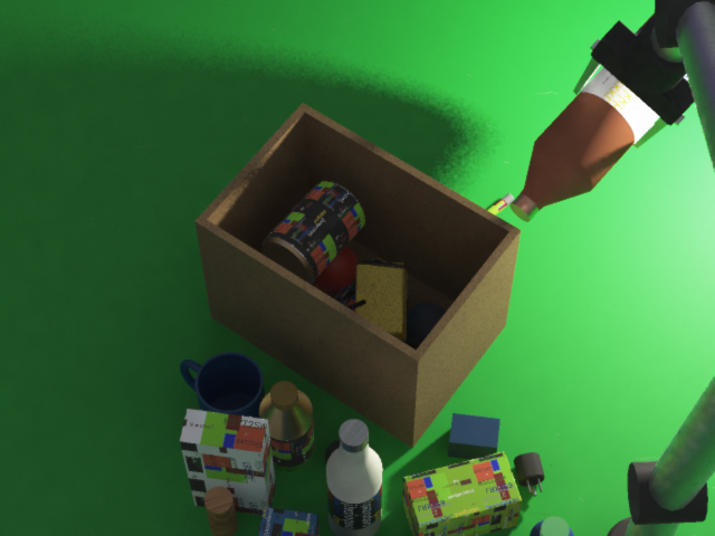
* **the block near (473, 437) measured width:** 5 cm
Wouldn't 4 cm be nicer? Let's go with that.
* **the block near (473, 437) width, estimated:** 5 cm
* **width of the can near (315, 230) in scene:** 7 cm
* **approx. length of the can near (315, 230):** 12 cm
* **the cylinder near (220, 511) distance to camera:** 172 cm
